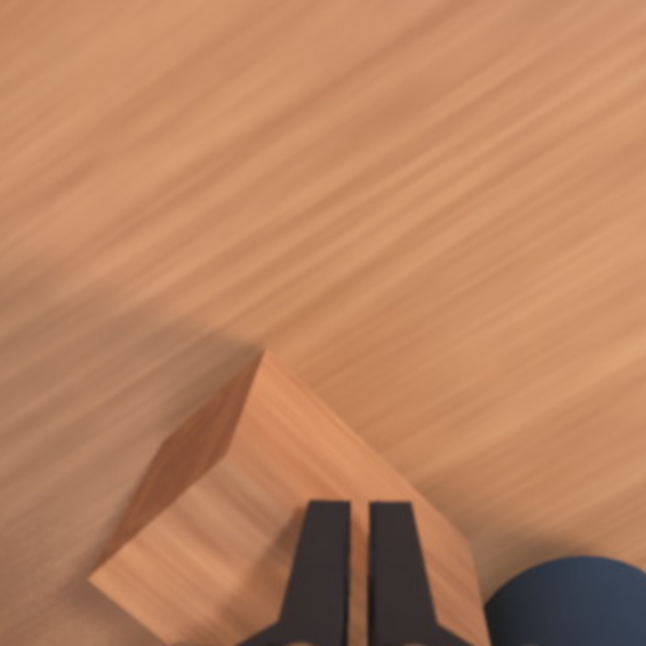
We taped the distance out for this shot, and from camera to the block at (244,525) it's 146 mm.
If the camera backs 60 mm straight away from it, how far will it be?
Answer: 206 mm
